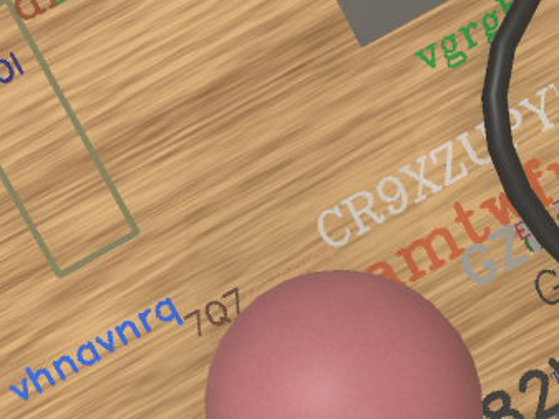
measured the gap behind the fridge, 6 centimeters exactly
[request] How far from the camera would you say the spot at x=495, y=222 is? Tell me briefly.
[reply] About 22 centimeters from the camera.
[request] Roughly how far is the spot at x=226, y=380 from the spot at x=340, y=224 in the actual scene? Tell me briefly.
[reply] It's about 6 centimeters.
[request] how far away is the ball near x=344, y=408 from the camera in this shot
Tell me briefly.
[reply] Approximately 15.3 centimeters.
